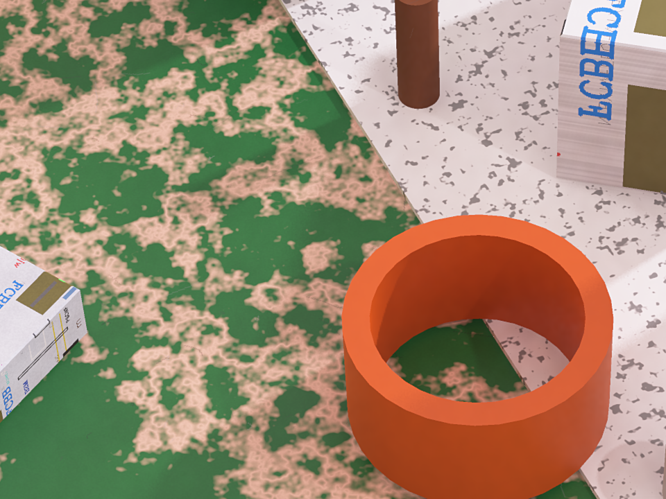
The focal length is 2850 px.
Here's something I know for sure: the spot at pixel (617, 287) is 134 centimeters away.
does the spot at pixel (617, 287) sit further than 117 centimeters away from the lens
yes
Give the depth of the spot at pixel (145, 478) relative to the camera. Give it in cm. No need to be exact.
128 centimeters
